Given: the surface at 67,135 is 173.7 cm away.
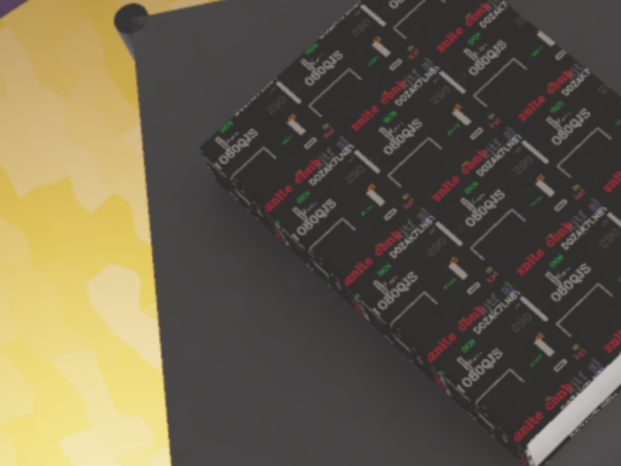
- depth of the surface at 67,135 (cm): 173.7
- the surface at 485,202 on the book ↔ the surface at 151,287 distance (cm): 70.3
